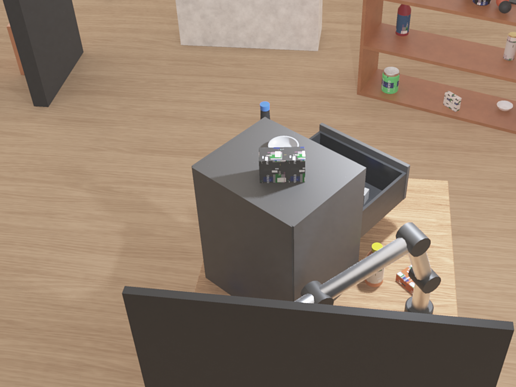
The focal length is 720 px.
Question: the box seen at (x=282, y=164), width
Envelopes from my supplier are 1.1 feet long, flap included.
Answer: Around 0.4 feet.

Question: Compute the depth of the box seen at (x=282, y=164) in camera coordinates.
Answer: Around 5.7 feet.

